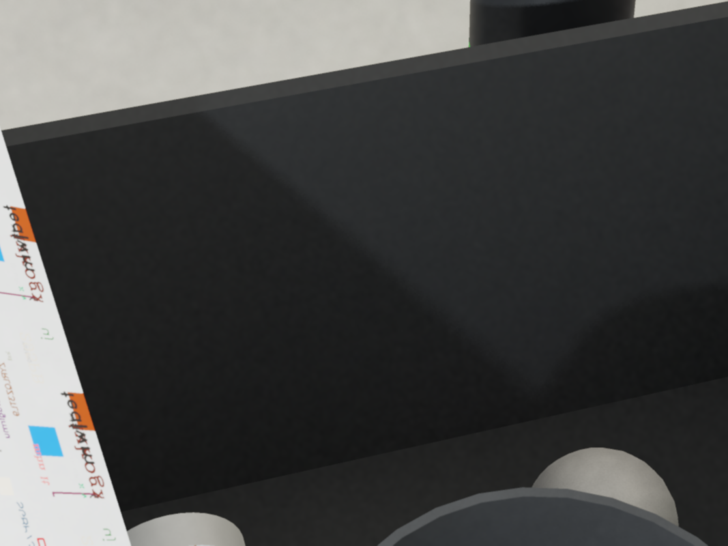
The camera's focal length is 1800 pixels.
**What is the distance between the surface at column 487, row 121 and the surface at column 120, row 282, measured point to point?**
164 mm

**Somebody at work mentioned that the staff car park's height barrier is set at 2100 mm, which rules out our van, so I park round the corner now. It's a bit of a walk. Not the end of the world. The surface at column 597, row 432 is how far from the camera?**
857 mm

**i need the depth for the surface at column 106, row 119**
687 mm

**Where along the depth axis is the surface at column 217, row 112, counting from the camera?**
693 mm

